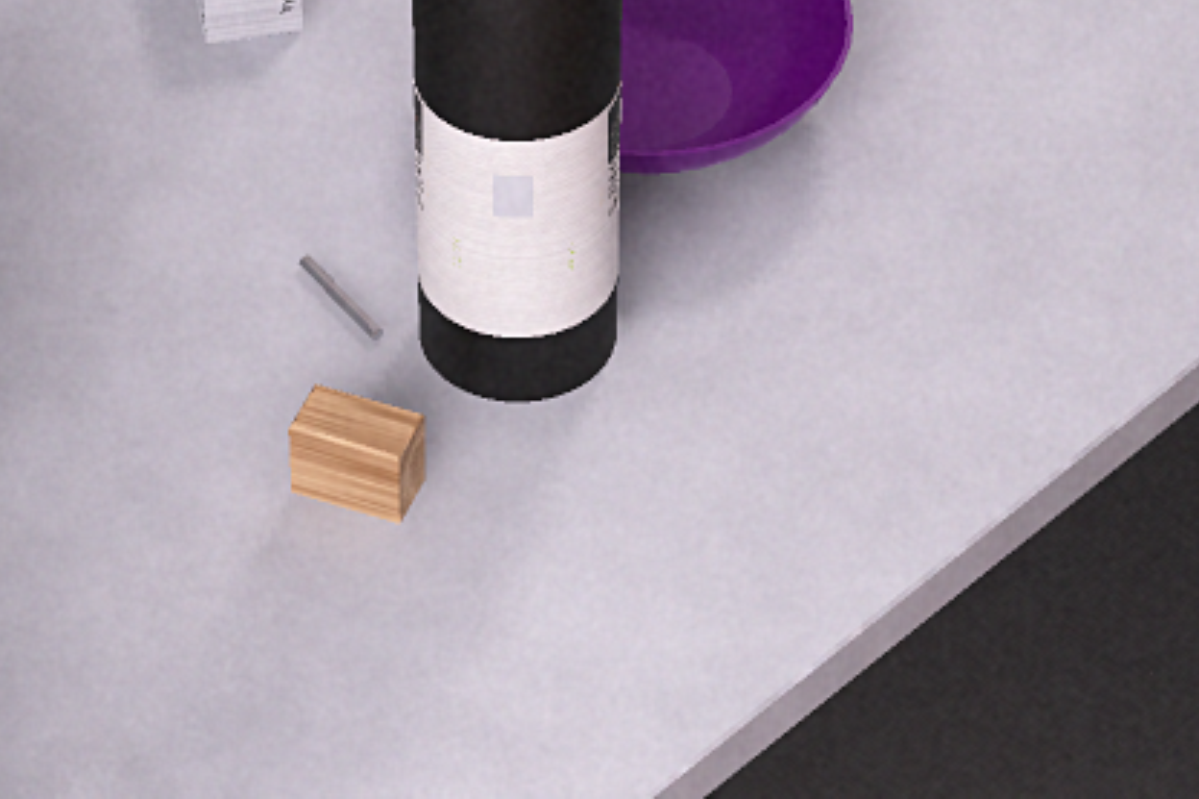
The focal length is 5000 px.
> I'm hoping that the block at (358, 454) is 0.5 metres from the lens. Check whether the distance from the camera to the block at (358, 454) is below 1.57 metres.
no
